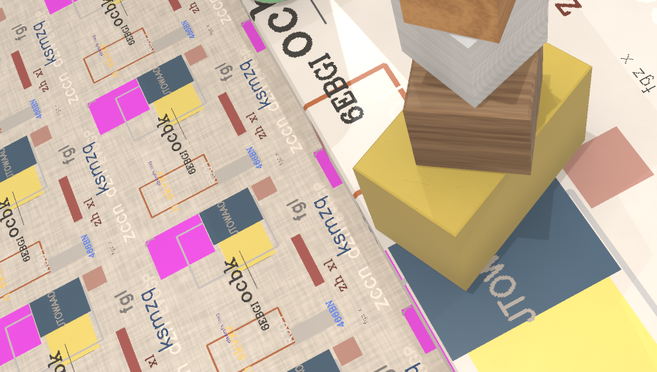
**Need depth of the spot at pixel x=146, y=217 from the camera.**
About 1.25 m.

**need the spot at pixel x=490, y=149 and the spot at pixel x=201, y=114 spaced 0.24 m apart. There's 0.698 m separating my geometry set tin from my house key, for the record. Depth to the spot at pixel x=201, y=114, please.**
About 1.307 m.

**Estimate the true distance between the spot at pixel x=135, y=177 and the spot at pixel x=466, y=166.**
About 0.933 m.

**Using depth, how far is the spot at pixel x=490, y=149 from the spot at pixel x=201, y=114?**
About 0.954 m.

